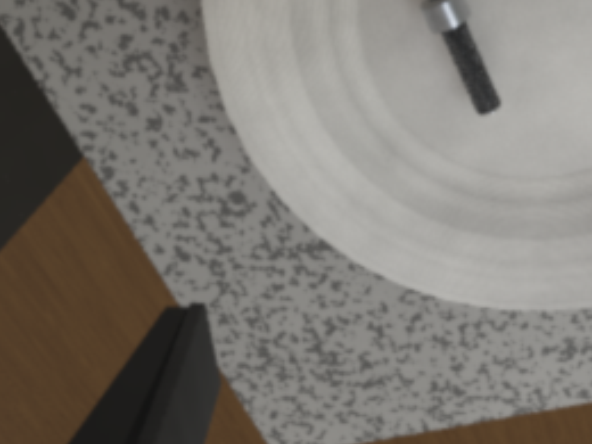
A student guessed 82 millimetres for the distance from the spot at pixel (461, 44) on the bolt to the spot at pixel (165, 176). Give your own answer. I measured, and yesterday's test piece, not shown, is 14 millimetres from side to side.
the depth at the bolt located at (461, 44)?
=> 202 millimetres from the camera.
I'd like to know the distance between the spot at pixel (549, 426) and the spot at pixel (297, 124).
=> Estimated: 1419 millimetres.
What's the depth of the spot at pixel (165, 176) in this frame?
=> It's about 261 millimetres away.
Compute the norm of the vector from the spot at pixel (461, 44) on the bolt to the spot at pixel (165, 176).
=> That's roughly 112 millimetres.
